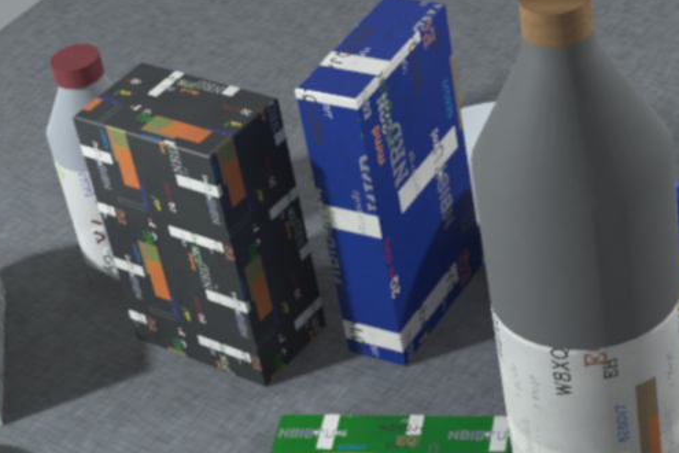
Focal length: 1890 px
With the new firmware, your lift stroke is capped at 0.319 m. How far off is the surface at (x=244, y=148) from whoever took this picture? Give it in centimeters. 101.7 cm
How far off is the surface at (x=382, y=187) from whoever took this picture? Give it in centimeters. 101.9 cm
